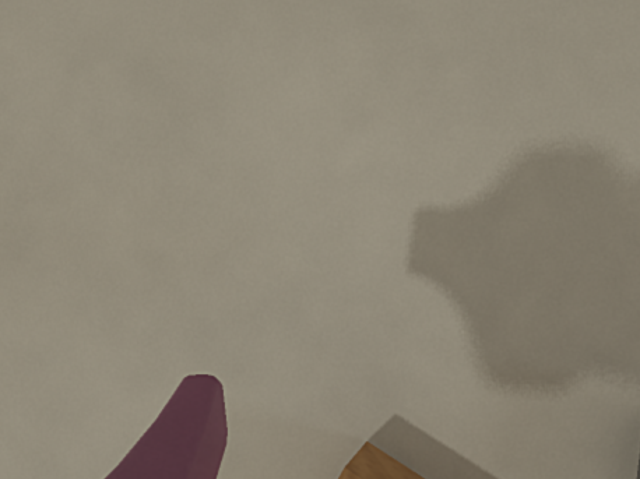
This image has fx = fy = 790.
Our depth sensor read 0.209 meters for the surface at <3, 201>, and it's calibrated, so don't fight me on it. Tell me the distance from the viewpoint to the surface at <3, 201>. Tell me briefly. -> Relative to the camera, the surface at <3, 201> sits at a depth of 0.209 meters.
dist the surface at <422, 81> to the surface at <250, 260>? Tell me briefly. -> Taking depth into account, the surface at <422, 81> and the surface at <250, 260> are 0.059 meters apart.
